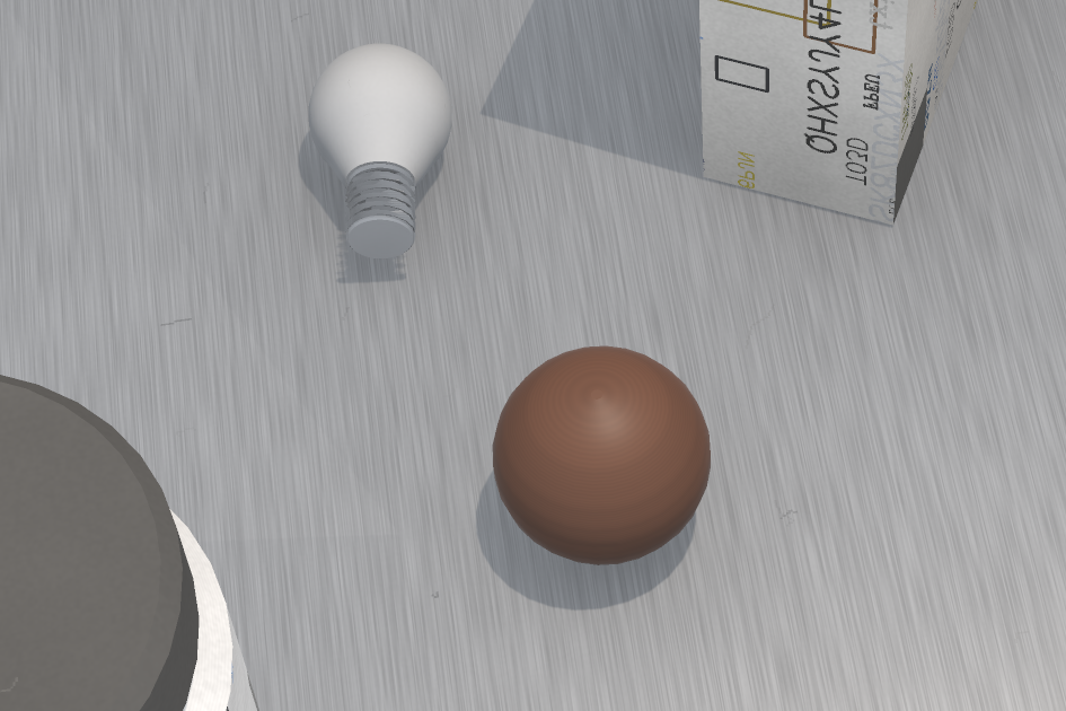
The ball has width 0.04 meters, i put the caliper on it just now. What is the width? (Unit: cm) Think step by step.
Actual size = 4.0 cm (from the question)
No estimate is needed, so the answer is 4.0 cm.
